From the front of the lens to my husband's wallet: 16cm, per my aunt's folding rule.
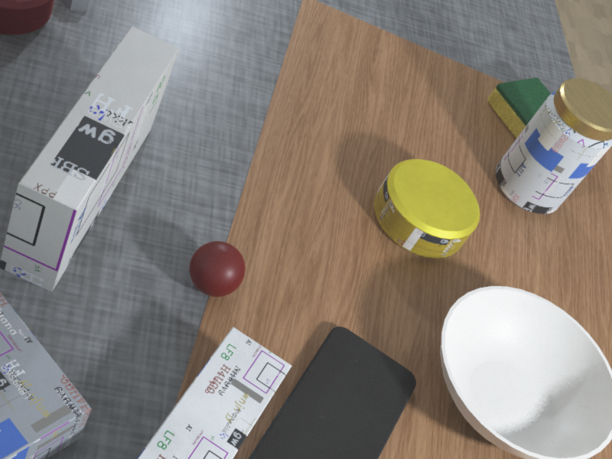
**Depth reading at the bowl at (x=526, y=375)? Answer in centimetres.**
77.2cm.

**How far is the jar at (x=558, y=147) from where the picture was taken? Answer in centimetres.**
84.3cm.

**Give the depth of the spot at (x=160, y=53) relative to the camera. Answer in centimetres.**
71.9cm.

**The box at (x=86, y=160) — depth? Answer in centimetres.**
63.1cm.

